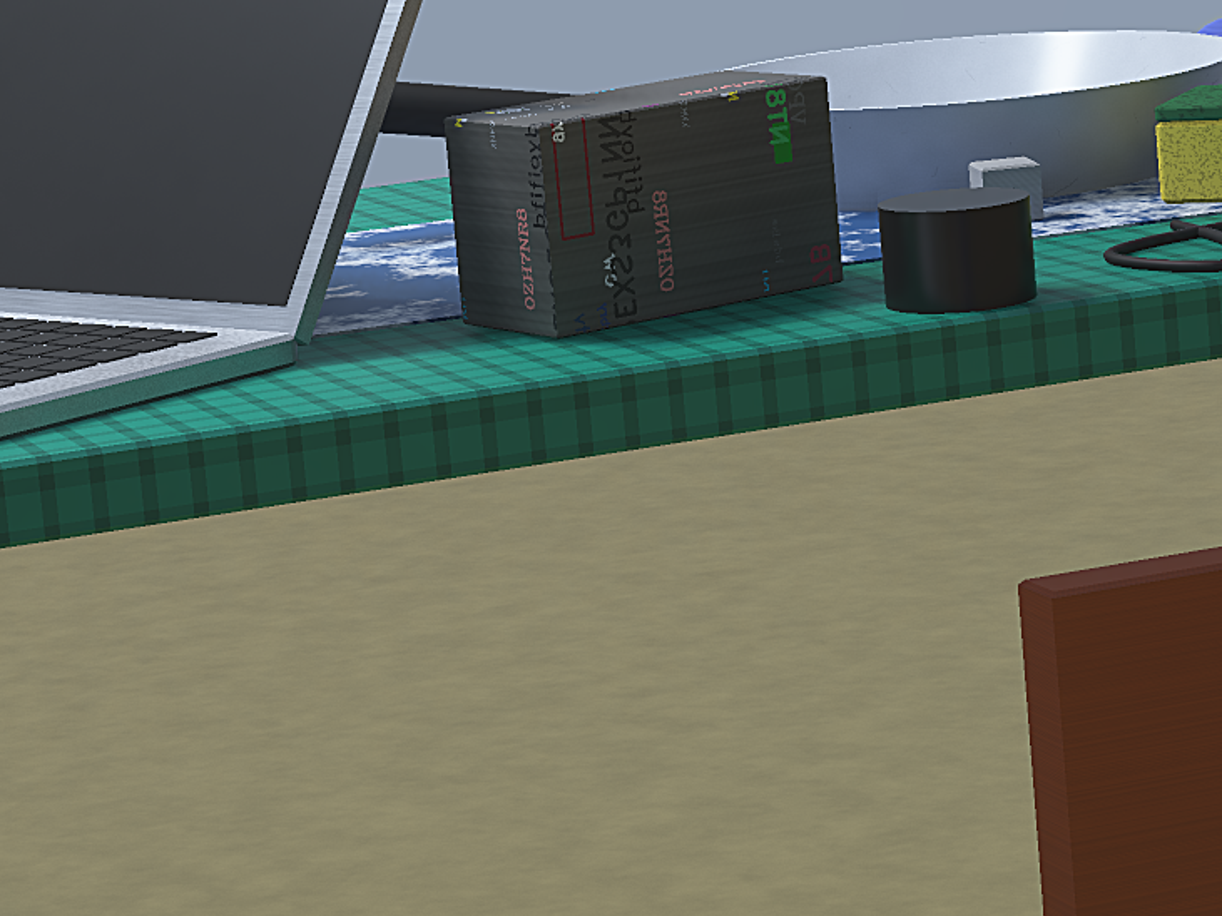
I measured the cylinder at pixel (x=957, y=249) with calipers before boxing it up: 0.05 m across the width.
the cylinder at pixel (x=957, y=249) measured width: 0.05 m
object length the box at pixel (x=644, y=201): 0.14 m
